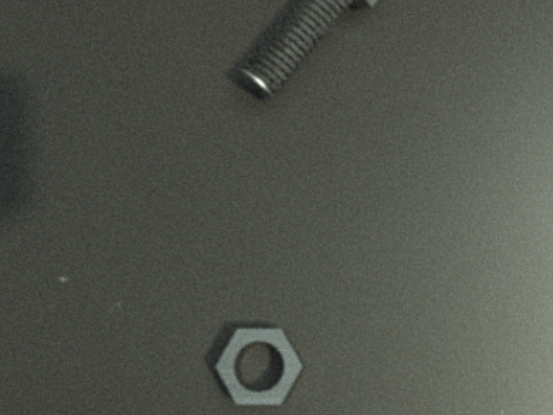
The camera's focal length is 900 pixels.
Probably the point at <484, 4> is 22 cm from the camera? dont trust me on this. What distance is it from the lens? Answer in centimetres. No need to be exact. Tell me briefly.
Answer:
I'd estimate 16 cm.
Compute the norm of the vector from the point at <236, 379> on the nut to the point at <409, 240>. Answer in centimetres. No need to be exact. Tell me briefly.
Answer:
They're about 4 cm apart.
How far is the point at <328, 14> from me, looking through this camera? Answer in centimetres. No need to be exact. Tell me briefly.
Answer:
The point at <328, 14> sits about 16 cm away.
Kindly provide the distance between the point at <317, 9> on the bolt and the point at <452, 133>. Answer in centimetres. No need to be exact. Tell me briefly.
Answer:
My estimate is 3 cm.
